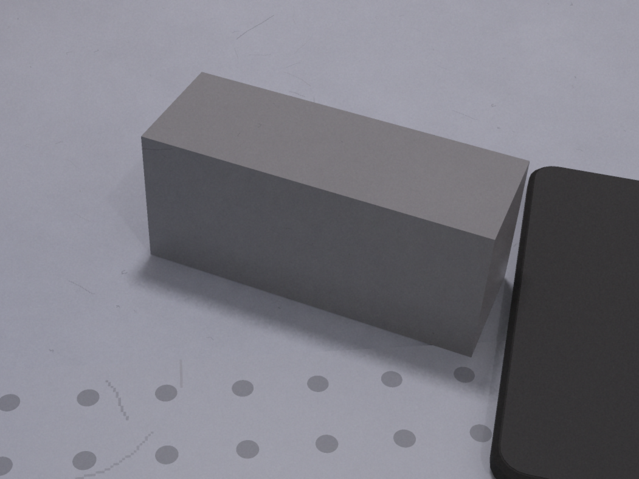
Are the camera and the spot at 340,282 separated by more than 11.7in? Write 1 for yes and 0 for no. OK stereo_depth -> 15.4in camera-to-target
1
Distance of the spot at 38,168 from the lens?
18.1in
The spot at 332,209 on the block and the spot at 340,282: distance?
1.3in
